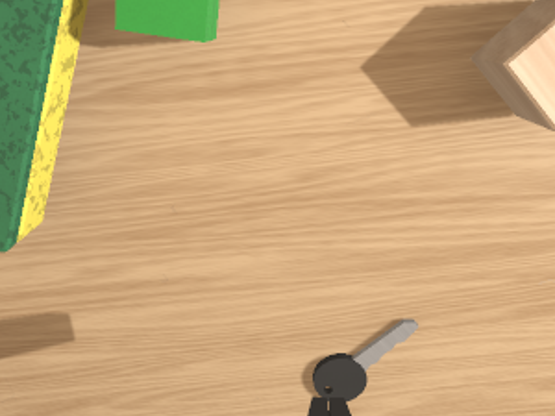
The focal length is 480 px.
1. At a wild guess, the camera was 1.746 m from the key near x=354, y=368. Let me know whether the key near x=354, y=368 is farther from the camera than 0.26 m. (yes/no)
no
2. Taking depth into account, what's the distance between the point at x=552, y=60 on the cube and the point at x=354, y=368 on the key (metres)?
Looks like 0.141 m.
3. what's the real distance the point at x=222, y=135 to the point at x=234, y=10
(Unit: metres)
approx 0.044 m
